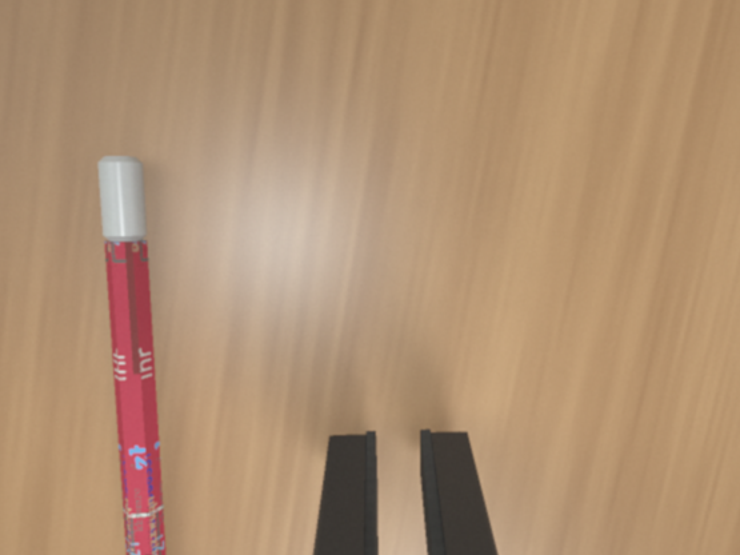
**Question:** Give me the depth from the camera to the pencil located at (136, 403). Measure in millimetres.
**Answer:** 114 millimeters

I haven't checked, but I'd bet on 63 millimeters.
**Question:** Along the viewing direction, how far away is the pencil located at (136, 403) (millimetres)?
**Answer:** 114 millimeters

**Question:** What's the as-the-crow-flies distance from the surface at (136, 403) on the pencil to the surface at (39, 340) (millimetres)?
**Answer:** 21 millimeters

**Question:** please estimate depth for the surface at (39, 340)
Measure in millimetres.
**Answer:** 117 millimeters

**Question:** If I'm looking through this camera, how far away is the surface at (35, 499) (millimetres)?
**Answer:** 121 millimeters

